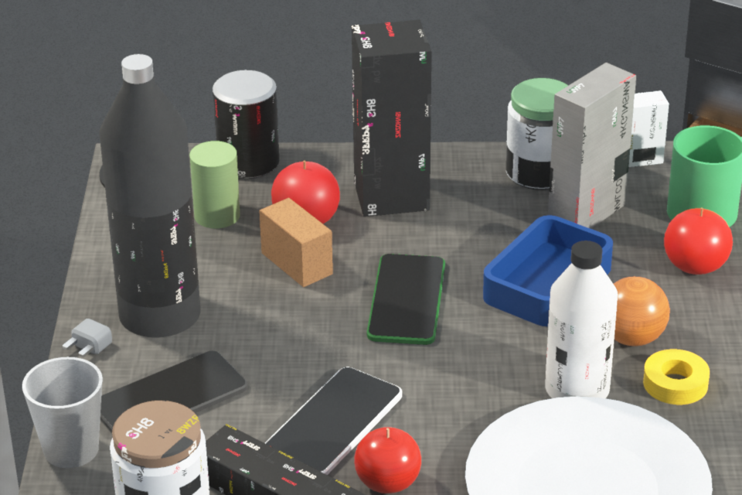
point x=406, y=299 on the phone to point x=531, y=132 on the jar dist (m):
0.27
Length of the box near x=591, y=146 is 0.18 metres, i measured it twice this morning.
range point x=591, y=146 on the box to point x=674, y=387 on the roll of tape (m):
0.32
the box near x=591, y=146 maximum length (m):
0.18
